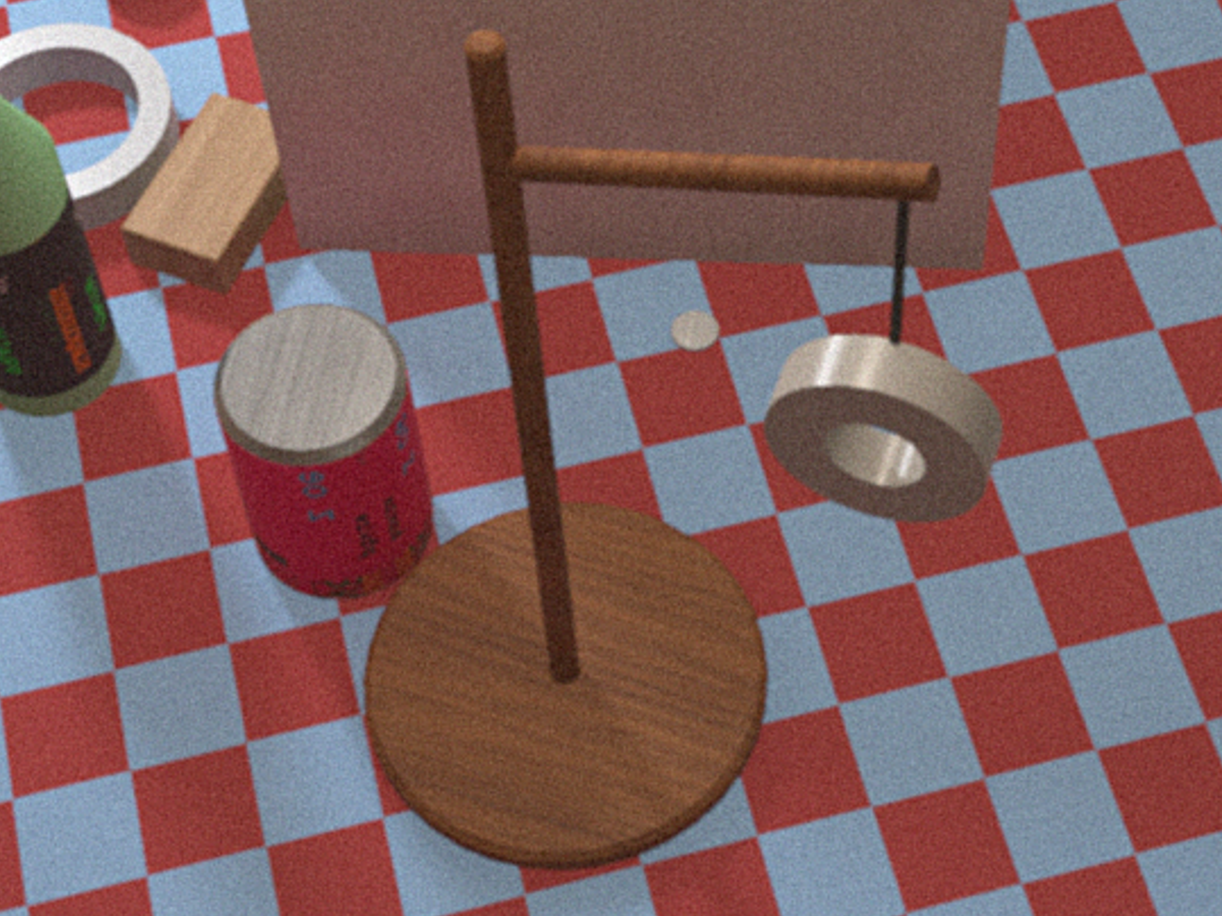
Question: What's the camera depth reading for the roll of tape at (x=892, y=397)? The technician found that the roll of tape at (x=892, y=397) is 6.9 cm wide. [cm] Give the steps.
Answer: Physical span = 6.9 cm, as given
Edges: (775, 392), (992, 465)
Span in the image = sqrt((992 - 775)**2 + (465 - 392)**2) = 229 px
Focal length ~ 2800 px
Depth = focal length * physical span / span in the image = 2800 * 6.9 / 229 = 84.4 cm
